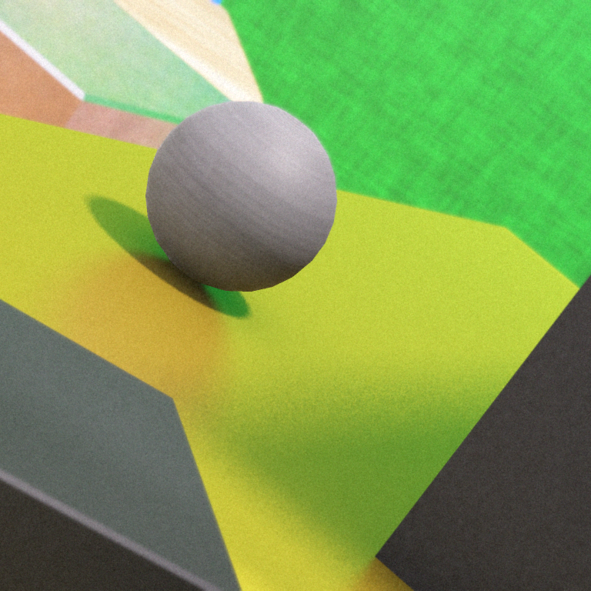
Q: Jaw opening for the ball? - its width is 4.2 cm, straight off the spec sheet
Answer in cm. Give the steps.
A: Actual span ≈ 4.2 cm (as stated)
Answer: 4.2 cm
